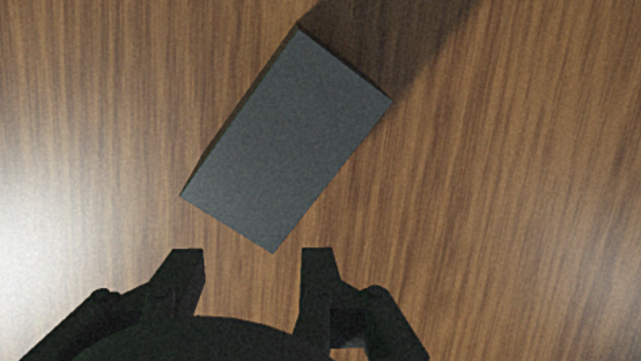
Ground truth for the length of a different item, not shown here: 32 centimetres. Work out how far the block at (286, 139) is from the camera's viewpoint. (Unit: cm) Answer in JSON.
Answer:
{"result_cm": 24.1}
